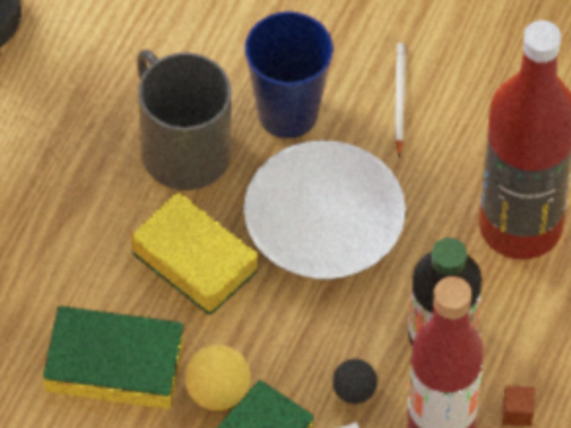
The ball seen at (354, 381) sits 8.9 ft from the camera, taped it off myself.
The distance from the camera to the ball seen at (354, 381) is 8.9 ft.
